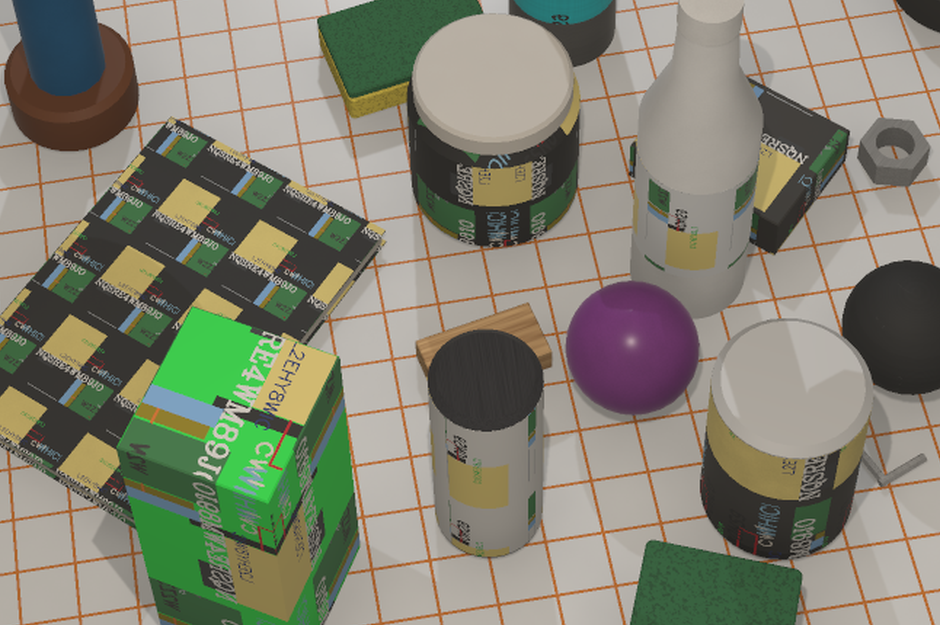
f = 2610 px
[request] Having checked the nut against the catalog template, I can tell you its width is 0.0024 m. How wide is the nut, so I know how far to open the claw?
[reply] That 0.0024 m doesn't fit this picture. I'd estimate 0.04 m.
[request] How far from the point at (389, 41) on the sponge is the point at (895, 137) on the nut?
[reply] Approximately 0.28 m.
